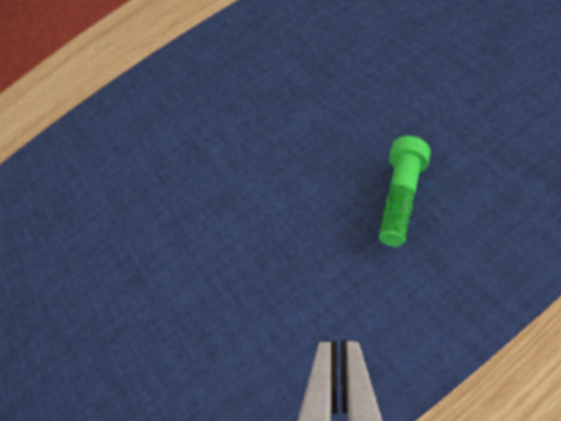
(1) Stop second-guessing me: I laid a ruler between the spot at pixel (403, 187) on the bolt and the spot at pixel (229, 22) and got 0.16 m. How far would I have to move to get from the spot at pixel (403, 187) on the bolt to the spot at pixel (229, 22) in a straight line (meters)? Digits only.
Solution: 0.16
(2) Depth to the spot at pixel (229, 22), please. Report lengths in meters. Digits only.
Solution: 0.31
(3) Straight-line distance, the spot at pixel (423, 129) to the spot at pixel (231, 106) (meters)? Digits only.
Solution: 0.09
